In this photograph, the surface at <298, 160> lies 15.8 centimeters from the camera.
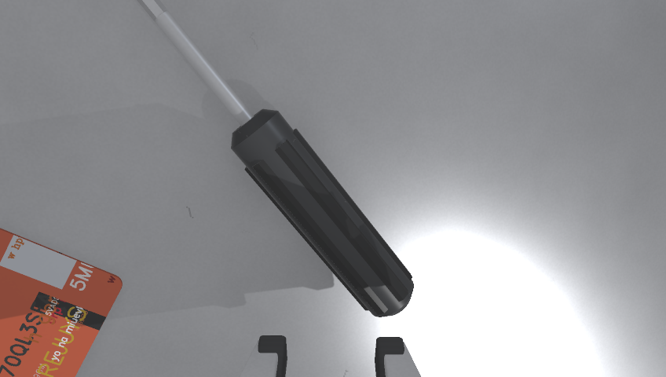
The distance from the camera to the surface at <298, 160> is 15.8 centimeters.
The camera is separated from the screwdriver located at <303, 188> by 16 centimeters.
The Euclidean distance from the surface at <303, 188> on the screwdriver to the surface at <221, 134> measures 4.2 centimeters.
